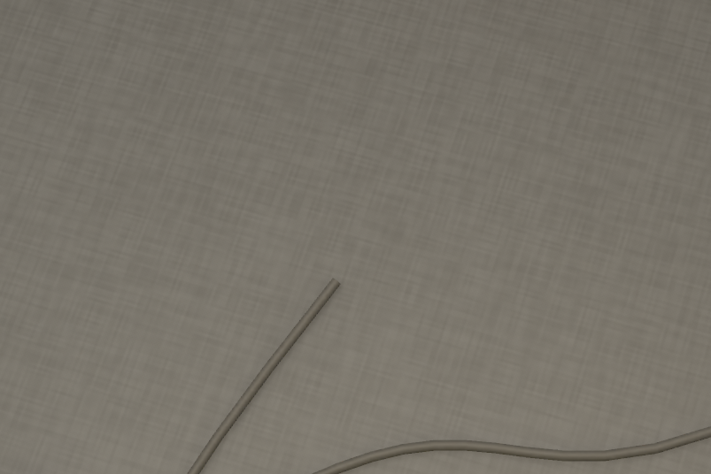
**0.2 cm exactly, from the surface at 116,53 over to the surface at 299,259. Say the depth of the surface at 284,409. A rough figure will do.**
1.4 m

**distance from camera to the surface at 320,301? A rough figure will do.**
1.4 m

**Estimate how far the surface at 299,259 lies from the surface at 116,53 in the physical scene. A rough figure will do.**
That 0.2 cm doesn't fit this picture. I'd estimate 0.2 m.

